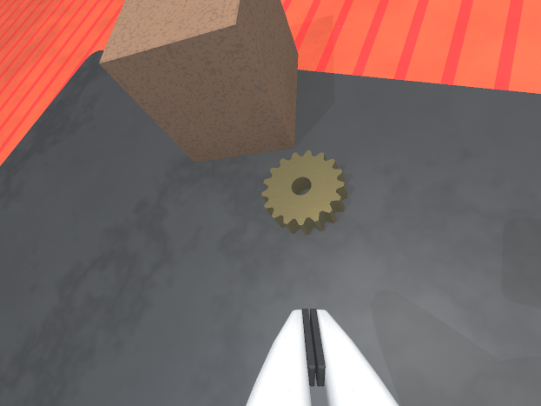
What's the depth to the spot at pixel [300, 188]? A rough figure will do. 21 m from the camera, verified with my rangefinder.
21 m can't be right. It looks like about 21 centimetres.
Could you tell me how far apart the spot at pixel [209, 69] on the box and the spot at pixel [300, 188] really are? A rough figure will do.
Looks like 9 centimetres.
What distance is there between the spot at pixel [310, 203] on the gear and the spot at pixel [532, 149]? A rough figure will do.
That's roughly 12 centimetres.
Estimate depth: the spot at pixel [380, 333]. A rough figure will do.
I'd say 17 centimetres.
